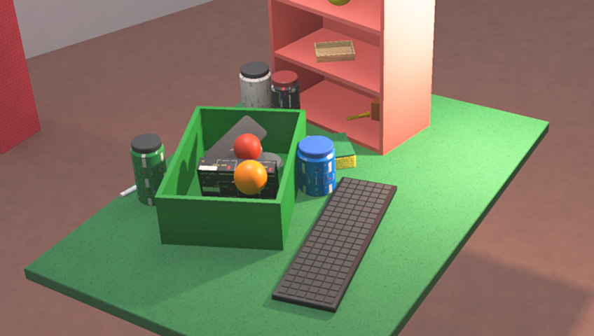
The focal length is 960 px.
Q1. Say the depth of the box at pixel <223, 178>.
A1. ~210cm

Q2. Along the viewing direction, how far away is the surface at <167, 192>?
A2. ~201cm

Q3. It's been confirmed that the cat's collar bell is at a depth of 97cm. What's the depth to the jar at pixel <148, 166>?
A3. ~208cm

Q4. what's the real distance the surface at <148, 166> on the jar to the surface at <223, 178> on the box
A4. ~16cm

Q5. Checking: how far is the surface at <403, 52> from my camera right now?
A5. ~220cm

